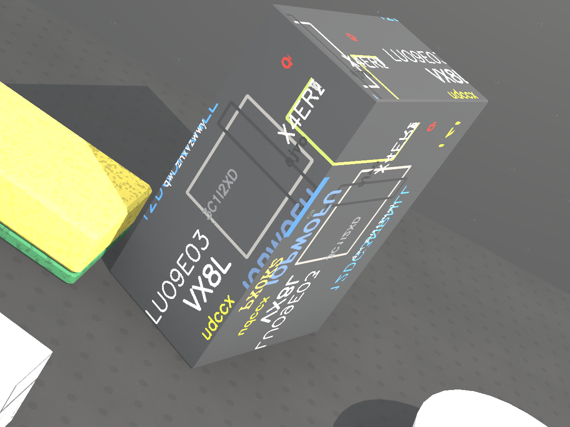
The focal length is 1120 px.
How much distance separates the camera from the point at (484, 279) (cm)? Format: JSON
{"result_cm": 74.2}
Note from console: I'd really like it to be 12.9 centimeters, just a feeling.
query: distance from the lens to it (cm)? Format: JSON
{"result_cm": 74.2}
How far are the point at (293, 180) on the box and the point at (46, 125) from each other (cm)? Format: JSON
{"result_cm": 14.4}
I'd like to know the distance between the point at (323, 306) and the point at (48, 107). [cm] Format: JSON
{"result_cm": 18.9}
